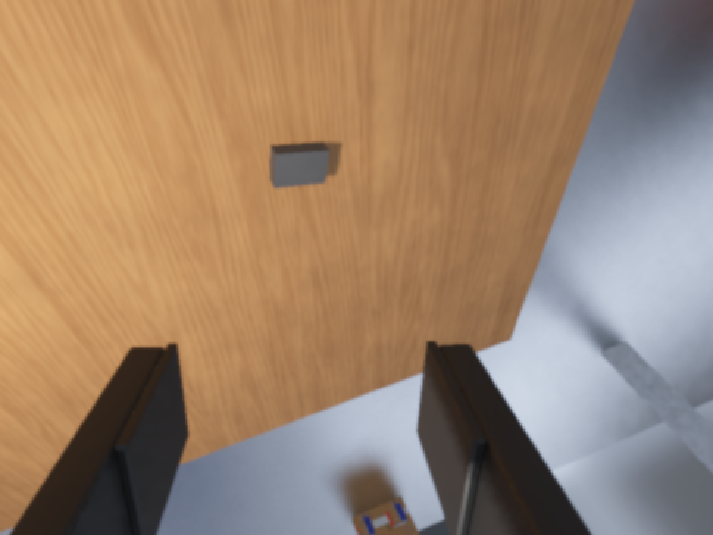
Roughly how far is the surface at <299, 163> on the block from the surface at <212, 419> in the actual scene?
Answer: 14.5 inches
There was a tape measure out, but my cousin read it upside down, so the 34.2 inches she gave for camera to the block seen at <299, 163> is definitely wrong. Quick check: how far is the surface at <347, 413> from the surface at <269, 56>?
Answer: 80.5 inches
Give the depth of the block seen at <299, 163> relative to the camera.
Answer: 14.5 inches
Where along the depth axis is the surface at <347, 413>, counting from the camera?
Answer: 86.3 inches
